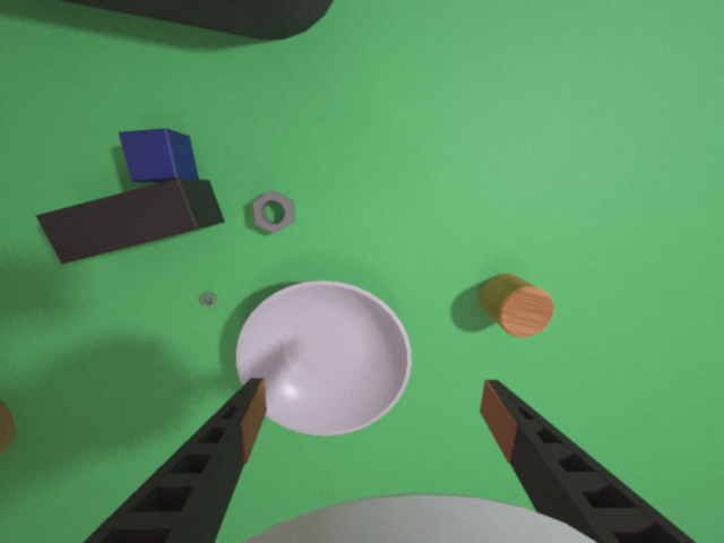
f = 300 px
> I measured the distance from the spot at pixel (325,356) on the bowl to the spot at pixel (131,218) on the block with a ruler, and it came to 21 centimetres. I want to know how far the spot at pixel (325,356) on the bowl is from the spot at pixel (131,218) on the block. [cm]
Based on your figure, 21 centimetres.
